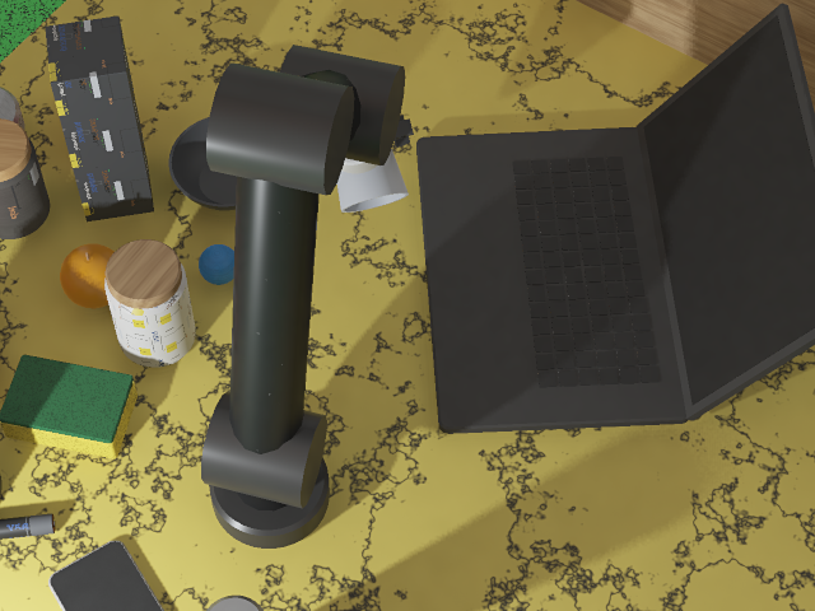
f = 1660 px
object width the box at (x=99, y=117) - 0.07 m
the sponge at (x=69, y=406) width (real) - 0.08 m
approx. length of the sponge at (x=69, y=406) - 0.12 m
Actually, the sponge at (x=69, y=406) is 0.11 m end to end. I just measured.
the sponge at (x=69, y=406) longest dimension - 0.11 m
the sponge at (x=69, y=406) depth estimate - 1.44 m
